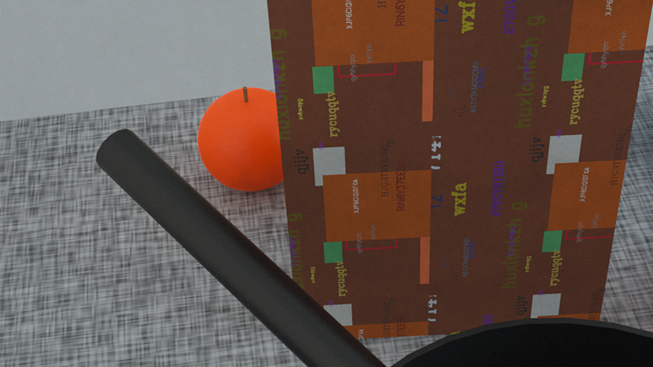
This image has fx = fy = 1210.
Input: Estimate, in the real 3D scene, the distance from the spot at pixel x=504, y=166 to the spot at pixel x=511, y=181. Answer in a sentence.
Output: It's about 10 millimeters.
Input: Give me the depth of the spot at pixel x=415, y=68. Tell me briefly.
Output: 517 millimeters, roughly.
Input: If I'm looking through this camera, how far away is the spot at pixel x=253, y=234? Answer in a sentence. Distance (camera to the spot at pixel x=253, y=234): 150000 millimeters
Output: I think there's been a mix-up: it looks like 699 millimeters, not 150000 millimeters.
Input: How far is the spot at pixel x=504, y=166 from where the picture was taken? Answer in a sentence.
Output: That's 557 millimeters.
